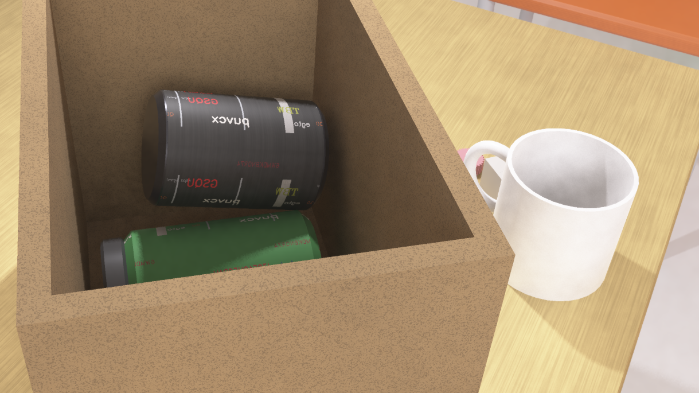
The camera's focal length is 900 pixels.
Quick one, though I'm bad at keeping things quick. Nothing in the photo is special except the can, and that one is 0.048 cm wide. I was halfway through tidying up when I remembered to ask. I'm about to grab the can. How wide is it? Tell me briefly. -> That 0.048 cm doesn't fit this picture. I'd estimate 7.2 cm.
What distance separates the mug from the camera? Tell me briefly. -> About 60.9 cm.
